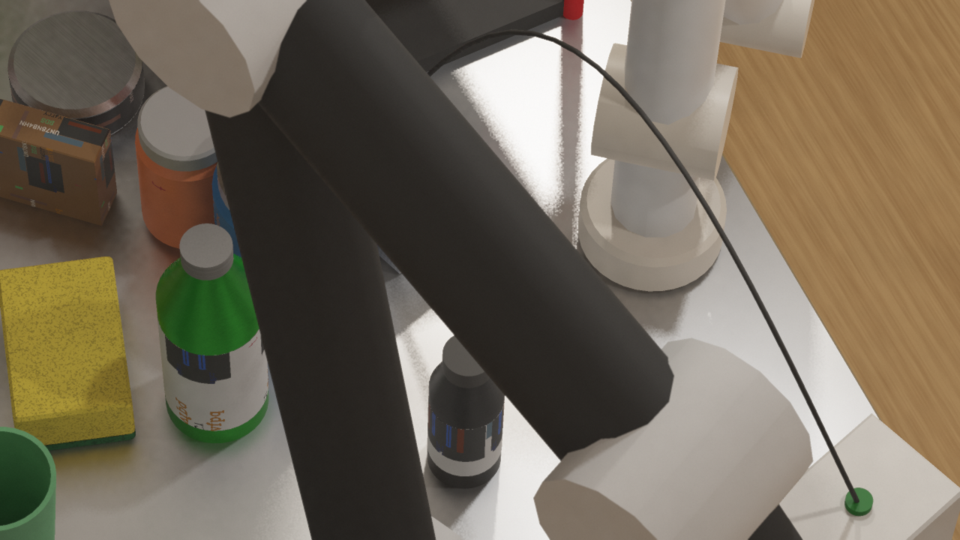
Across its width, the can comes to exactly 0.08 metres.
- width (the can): 0.08 metres
